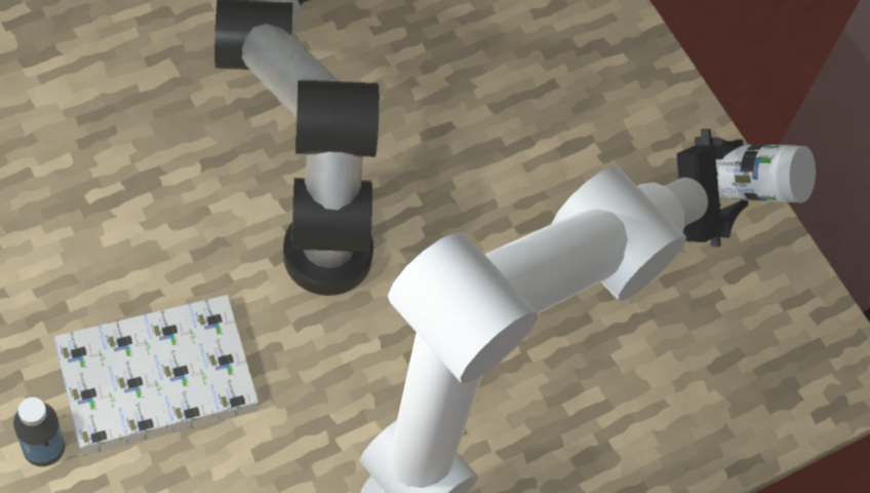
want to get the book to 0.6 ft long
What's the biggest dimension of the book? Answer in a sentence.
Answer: The overall length of the book works out to 0.7 ft.
